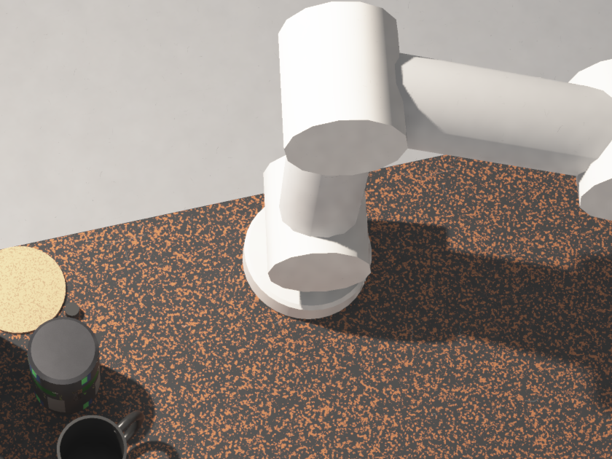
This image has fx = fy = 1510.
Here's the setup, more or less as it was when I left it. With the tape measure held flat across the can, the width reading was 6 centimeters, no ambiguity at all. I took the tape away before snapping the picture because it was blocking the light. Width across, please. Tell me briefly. 6 centimeters
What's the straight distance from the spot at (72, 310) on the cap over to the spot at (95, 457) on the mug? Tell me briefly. It comes to 14 centimeters.
